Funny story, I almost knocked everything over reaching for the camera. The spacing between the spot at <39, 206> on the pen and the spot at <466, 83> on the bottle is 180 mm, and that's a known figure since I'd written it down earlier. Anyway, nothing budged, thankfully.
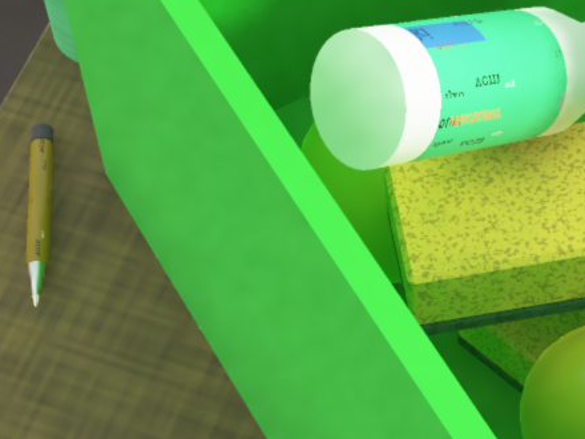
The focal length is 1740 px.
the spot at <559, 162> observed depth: 461 mm
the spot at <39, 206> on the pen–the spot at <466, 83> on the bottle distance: 180 mm
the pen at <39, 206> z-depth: 550 mm
